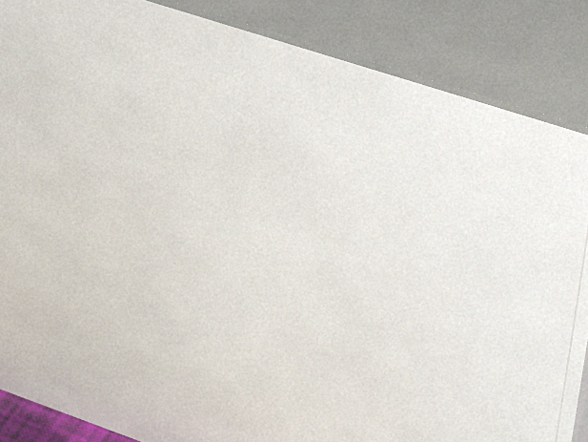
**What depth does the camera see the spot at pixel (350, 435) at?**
Roughly 1058 mm.

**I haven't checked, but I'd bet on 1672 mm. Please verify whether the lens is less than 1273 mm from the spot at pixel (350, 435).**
Yes.

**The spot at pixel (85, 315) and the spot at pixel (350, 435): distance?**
approx 133 mm

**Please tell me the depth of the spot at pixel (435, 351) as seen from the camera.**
Its depth is about 999 mm.

